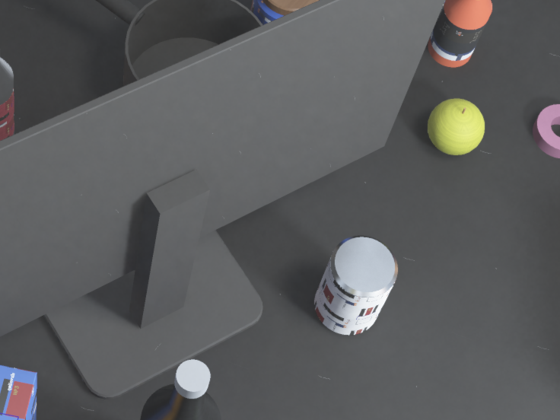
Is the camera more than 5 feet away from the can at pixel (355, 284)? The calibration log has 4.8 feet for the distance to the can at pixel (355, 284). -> no
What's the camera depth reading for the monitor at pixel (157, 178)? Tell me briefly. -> The distance from the camera to the monitor at pixel (157, 178) is 4.2 feet.
